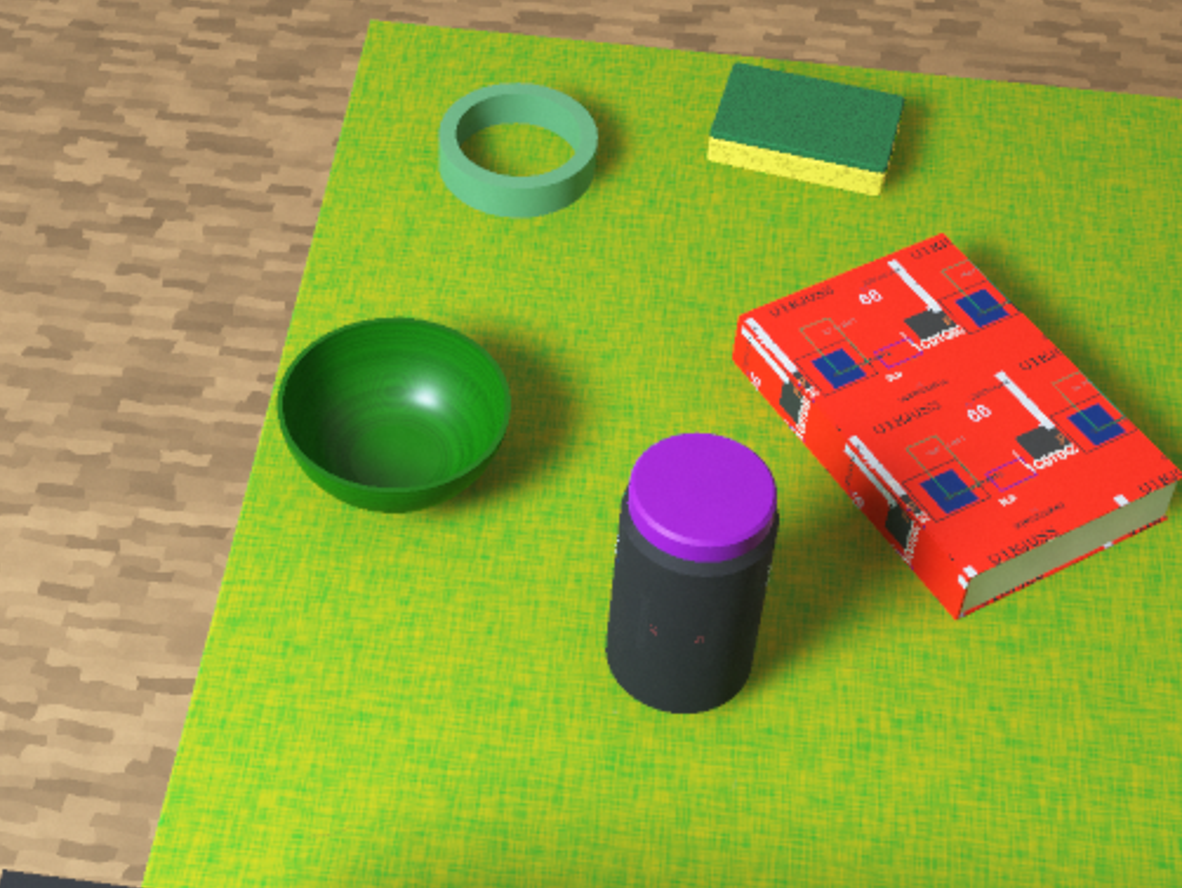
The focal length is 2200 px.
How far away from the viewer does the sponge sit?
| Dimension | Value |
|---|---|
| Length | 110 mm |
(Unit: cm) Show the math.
Real span = 11.0 cm (as stated)
Opposite edges: (720, 110), (893, 147)
Apparent span = sqrt((893 - 720)^2 + (147 - 110)^2) = 177 px
Distance from the camera = focal length * real span / apparent span = 2200 * 11.0 / 177 = 136.7 cm
